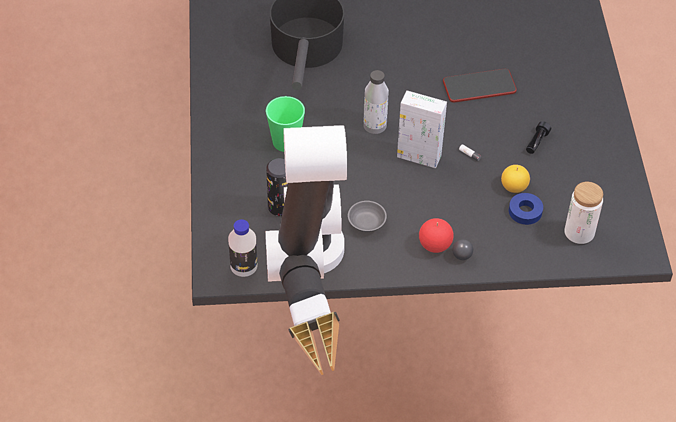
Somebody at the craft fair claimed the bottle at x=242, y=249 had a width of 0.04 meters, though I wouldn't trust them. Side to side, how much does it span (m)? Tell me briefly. Looks like 0.05 meters.
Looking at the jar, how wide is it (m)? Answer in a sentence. My estimate is 0.06 meters.
